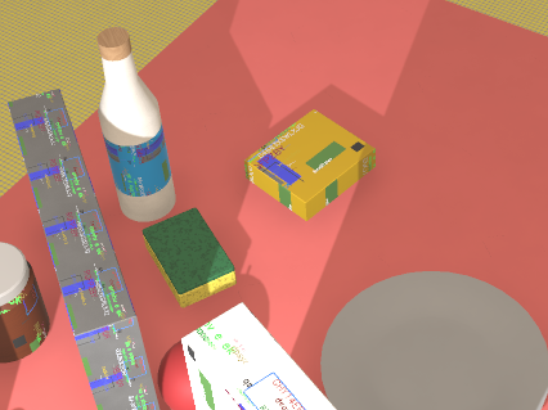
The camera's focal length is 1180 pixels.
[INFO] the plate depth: 111.5 cm
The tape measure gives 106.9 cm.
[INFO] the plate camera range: 106.9 cm
